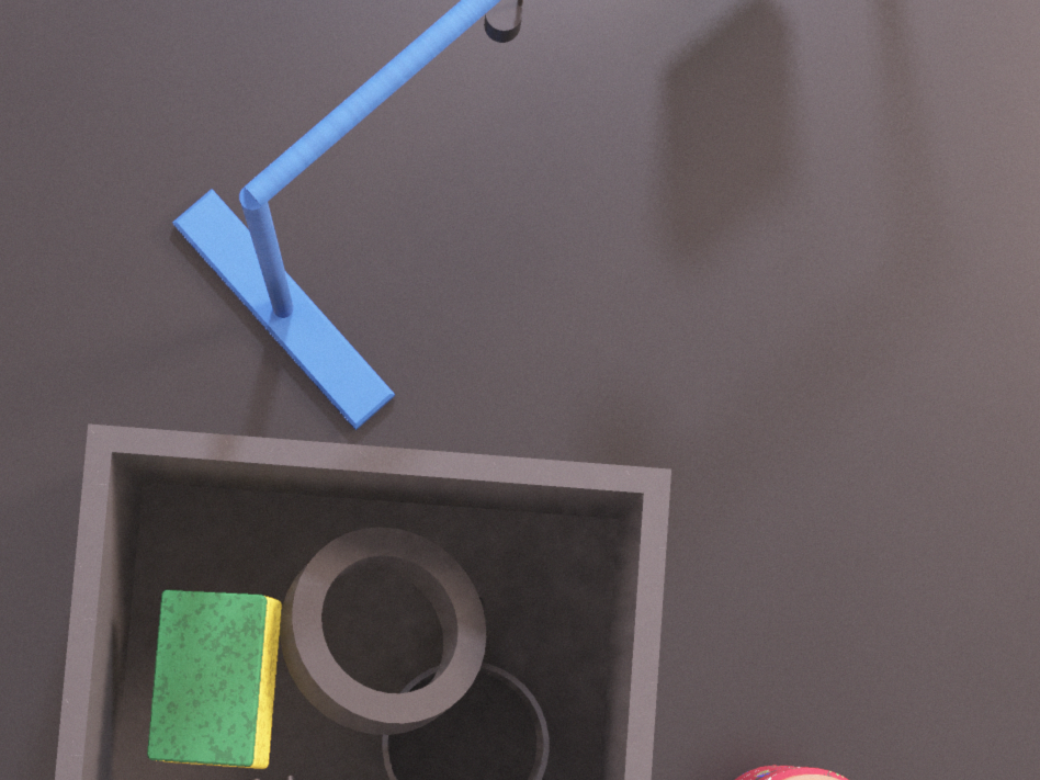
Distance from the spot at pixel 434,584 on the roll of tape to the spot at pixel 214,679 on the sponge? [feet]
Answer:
0.4
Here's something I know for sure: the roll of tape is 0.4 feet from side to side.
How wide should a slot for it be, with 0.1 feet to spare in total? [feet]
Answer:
0.5
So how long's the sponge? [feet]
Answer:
0.3
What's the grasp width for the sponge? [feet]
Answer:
0.2
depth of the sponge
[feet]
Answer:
5
